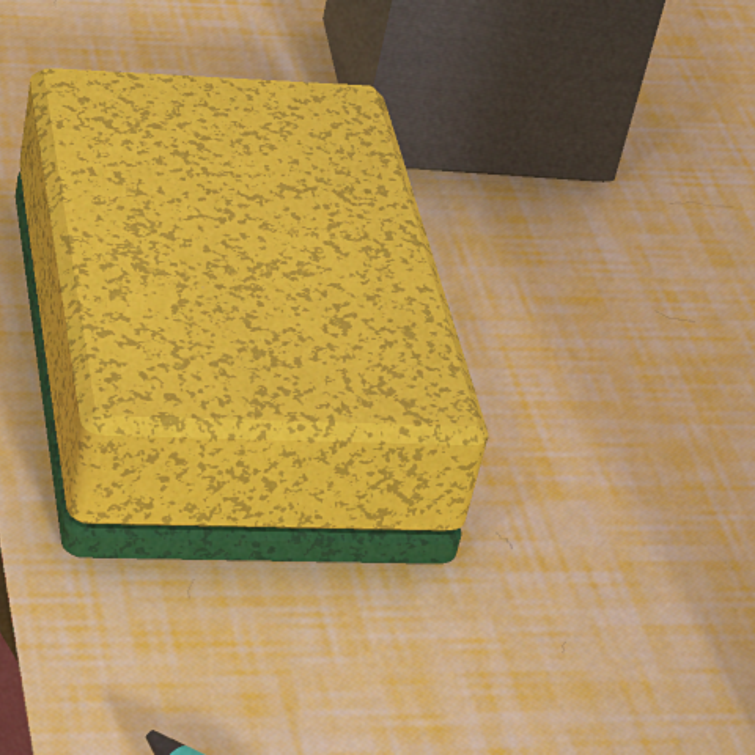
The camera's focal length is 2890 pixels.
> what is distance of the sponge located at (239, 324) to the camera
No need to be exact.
17 inches
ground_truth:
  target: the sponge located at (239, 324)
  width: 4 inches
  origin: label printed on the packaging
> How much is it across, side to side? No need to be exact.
4 inches
